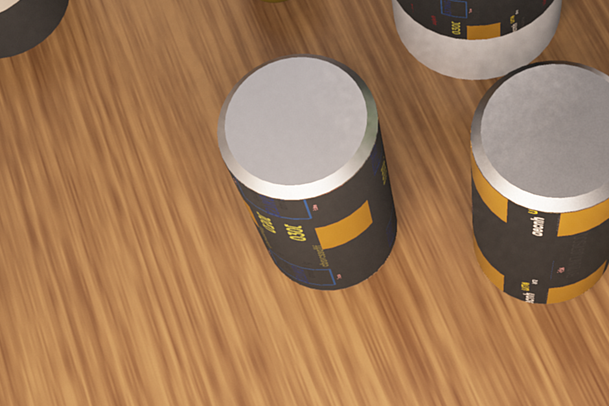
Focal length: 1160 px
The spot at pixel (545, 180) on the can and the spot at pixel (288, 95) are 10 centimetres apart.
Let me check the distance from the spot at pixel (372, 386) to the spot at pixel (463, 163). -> 11.2 centimetres
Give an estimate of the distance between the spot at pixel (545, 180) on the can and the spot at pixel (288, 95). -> 10 centimetres
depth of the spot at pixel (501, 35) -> 51.5 centimetres
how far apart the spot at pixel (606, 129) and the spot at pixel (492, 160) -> 4.1 centimetres
